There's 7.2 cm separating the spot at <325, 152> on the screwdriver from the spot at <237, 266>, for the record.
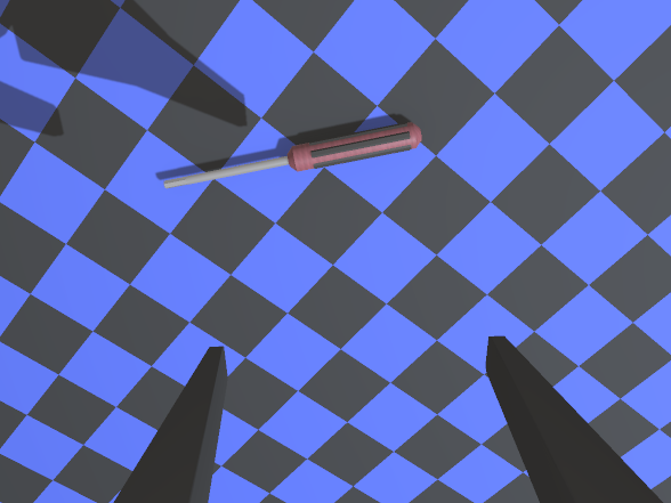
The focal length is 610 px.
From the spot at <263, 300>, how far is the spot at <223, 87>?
10.3 cm.
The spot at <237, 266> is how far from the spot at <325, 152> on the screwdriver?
7.2 cm.
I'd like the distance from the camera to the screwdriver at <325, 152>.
24.8 cm.
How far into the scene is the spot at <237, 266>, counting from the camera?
28.2 cm.
